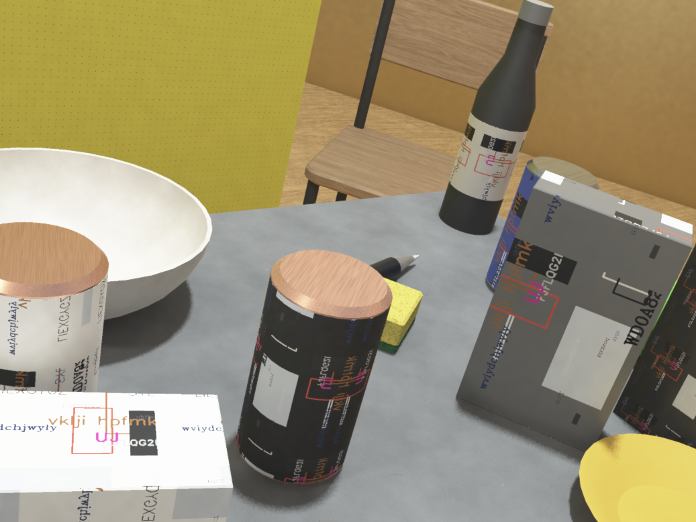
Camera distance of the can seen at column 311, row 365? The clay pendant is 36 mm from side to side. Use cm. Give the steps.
Real size ~ 6.3 cm
Endpoints: (254, 351), (366, 383)
Size in the image = sqrt((366 - 254)**2 + (383 - 351)**2) = 116 px
Focal length ~ 810 px
Depth = focal length * real size / size in the image = 810 * 6.3 / 116 = 44.0 cm
